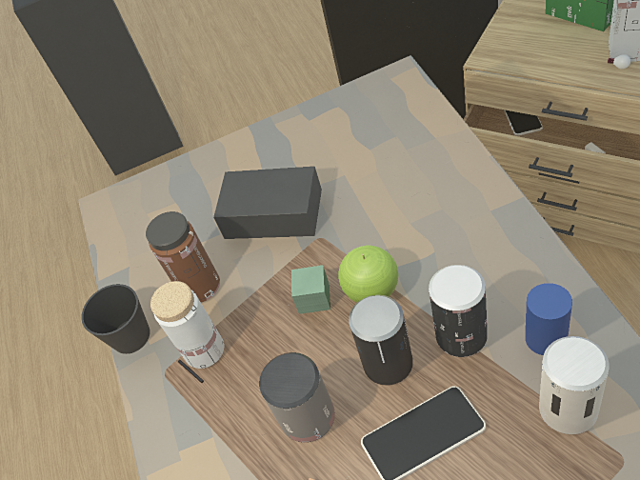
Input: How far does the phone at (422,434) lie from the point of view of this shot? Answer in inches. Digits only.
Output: 35.2
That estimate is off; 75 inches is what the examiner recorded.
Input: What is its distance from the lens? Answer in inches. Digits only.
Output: 75
